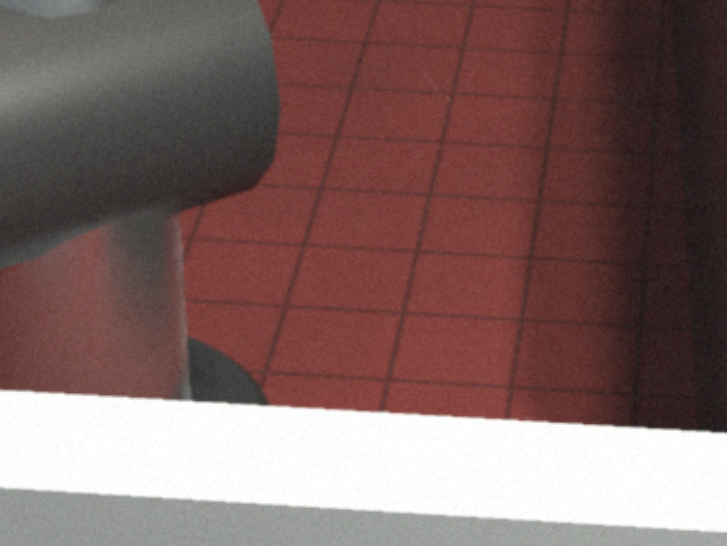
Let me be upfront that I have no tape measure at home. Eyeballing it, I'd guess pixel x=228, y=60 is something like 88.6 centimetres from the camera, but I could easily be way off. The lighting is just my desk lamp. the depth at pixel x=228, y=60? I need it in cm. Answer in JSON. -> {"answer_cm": 67.2}
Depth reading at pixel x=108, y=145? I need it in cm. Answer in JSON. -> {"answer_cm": 66}
